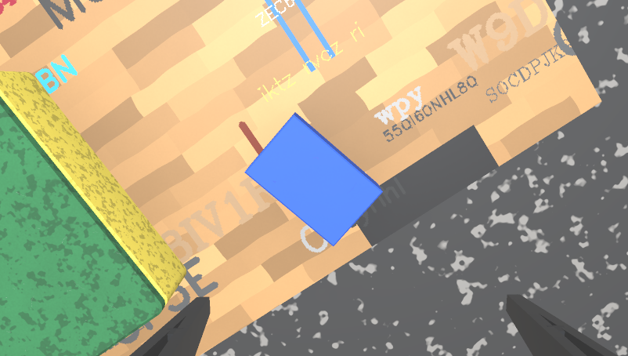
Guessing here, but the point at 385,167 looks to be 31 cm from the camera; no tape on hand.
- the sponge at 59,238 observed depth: 18.8 cm
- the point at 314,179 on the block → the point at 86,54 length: 10.6 cm
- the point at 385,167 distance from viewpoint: 22.5 cm
